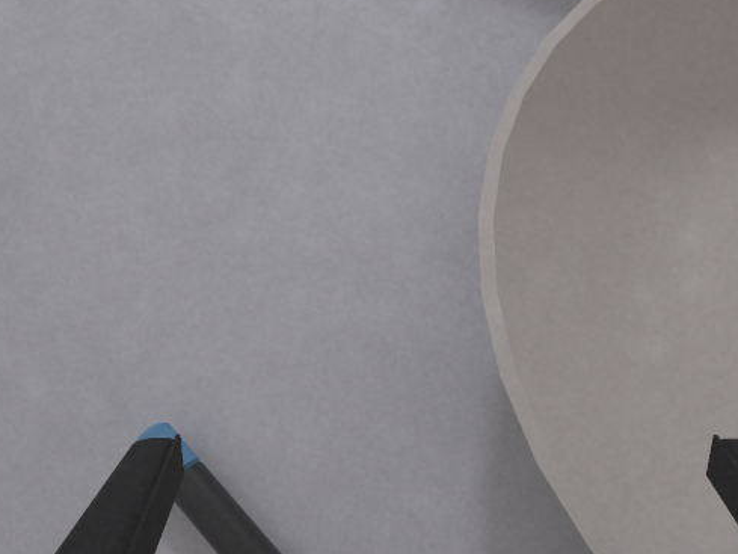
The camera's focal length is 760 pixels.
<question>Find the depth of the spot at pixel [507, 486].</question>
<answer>16.2 centimetres</answer>
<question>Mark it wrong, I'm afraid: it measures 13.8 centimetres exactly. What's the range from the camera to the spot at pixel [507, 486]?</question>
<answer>13.8 centimetres</answer>
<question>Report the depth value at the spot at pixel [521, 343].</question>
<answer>12.2 centimetres</answer>
